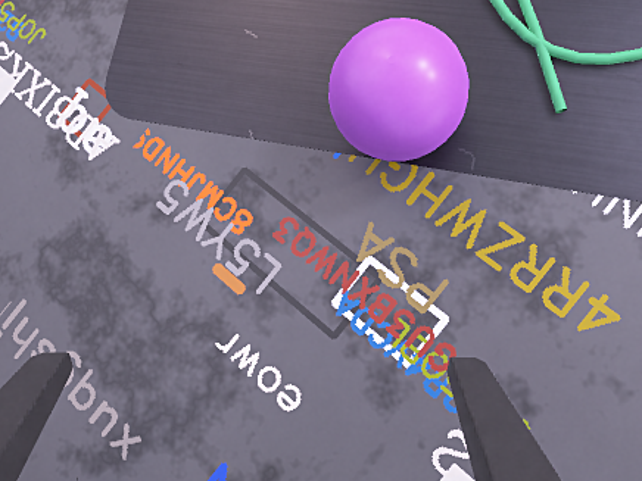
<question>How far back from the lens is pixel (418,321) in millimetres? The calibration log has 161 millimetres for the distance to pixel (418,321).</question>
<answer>161 millimetres</answer>
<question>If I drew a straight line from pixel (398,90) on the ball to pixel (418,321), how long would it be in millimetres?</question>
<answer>approx. 70 millimetres</answer>
